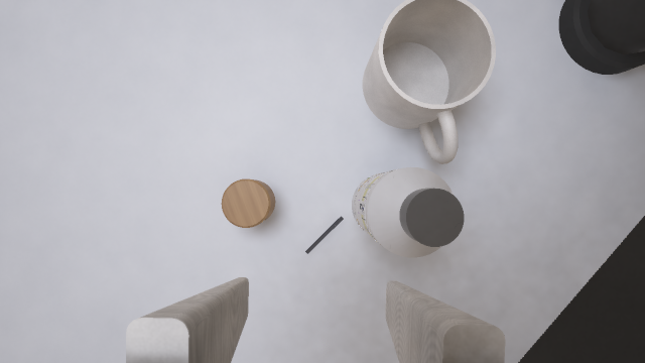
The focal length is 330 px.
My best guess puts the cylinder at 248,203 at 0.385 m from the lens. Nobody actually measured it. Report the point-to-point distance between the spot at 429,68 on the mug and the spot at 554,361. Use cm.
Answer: 63.3 cm
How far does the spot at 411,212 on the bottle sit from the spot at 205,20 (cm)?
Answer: 25.3 cm
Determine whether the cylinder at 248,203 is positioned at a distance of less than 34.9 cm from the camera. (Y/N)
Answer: Y
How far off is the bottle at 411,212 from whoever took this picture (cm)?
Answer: 16.9 cm
